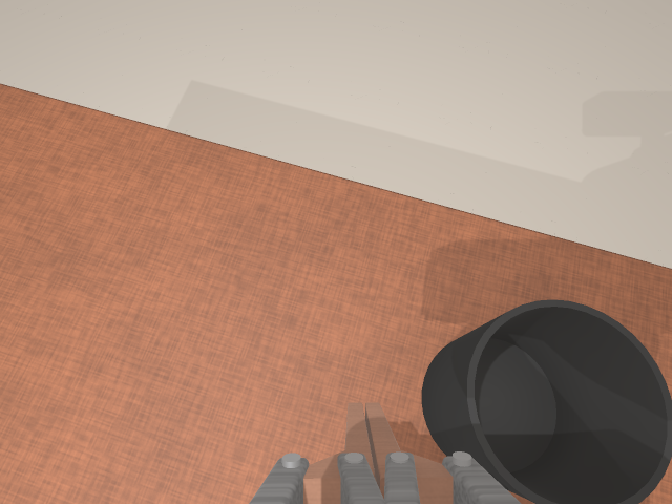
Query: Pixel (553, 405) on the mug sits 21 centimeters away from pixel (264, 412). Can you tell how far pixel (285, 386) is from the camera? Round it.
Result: 32 centimeters
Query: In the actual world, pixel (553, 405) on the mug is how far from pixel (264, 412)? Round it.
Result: 21 centimeters
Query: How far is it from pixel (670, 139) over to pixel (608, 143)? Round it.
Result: 21 centimeters
